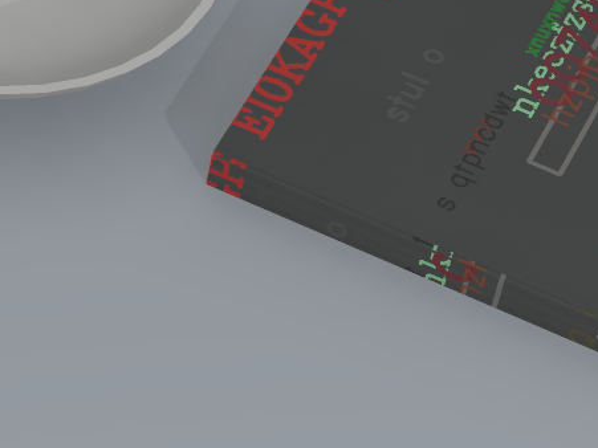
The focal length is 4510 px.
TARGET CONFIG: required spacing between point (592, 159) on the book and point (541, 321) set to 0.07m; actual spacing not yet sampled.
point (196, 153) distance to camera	1.23m
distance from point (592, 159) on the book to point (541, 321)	0.05m
